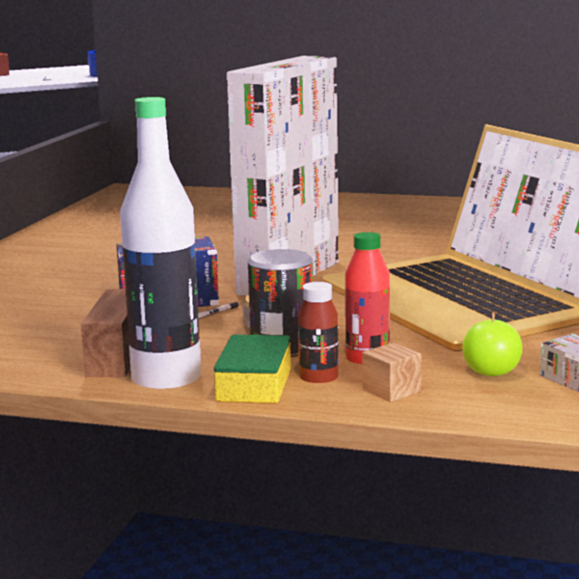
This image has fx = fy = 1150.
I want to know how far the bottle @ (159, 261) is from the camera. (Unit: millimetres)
Roughly 1186 mm.
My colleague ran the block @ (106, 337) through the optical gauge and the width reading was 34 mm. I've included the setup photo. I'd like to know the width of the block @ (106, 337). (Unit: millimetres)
34 mm wide.
